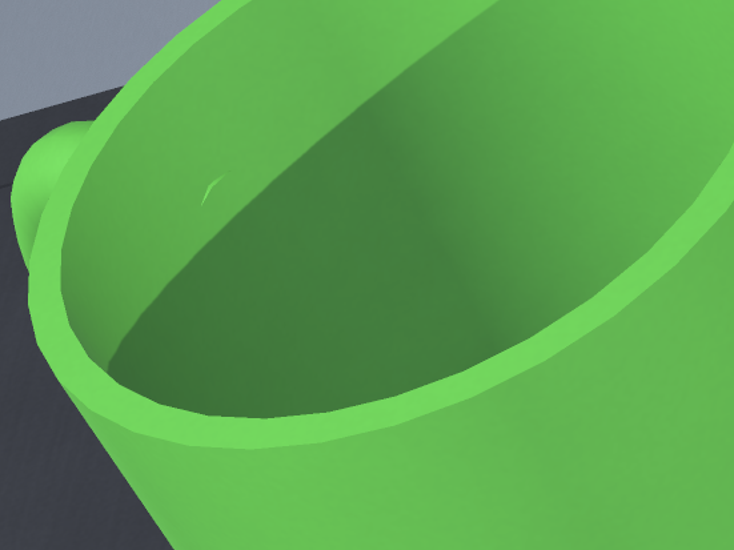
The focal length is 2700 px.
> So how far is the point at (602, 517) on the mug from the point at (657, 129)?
5.9 cm
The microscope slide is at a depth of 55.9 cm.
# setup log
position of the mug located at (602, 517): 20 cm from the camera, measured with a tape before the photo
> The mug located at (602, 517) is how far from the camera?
20 cm
